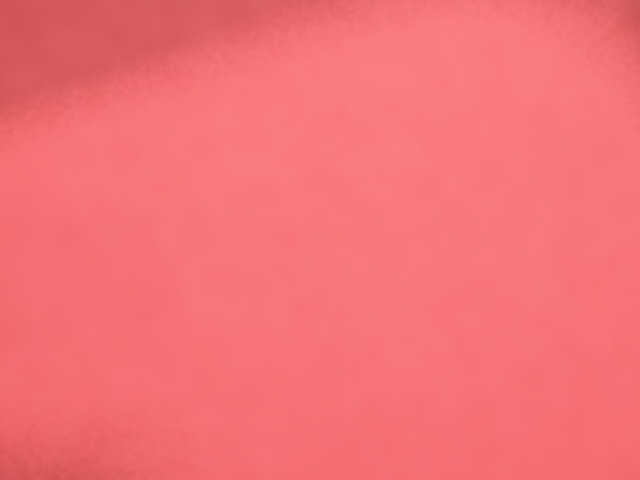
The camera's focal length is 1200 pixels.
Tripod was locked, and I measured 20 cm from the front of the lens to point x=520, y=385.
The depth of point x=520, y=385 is 20 cm.
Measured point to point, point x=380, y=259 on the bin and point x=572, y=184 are 3 cm apart.
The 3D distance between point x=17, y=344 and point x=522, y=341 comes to 8 cm.
